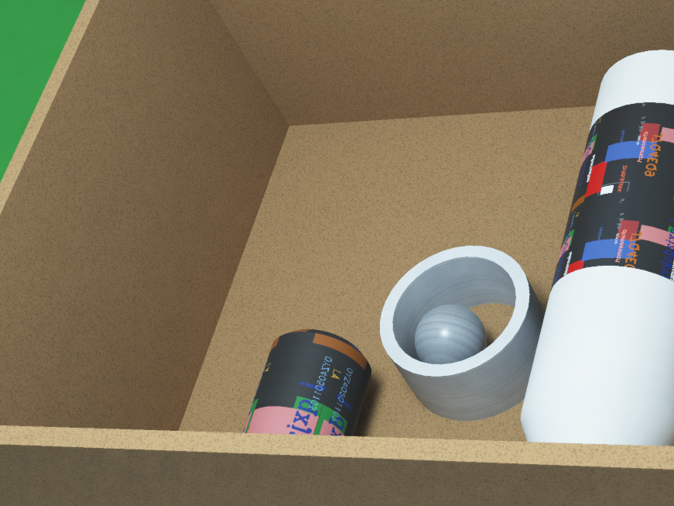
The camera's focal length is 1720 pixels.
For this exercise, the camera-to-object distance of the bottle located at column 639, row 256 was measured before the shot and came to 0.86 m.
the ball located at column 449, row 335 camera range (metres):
0.935
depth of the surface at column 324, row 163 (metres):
1.112
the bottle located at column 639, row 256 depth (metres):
0.86
